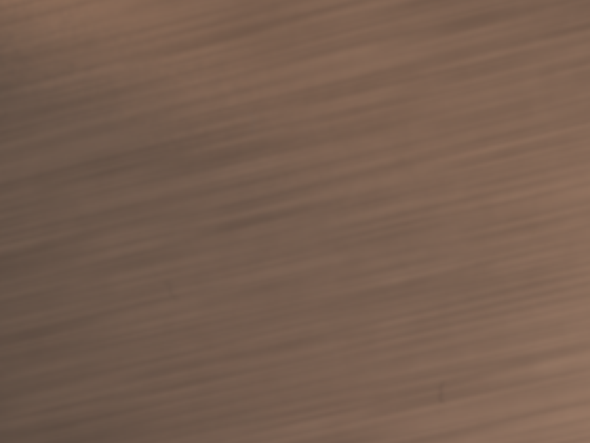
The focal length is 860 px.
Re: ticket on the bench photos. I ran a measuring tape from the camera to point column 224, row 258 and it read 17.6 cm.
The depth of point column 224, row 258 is 17.6 cm.
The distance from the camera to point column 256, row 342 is 17.9 cm.
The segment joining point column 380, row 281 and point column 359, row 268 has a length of 0.5 cm.
